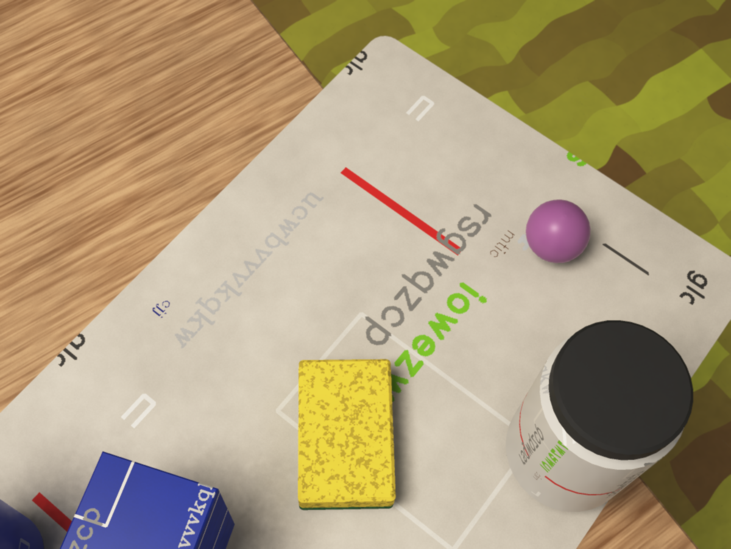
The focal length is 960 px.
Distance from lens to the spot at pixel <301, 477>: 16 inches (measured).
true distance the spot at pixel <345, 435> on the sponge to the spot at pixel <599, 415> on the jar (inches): 4.7
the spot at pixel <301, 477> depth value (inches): 16
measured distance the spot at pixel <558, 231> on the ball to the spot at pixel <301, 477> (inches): 6.4
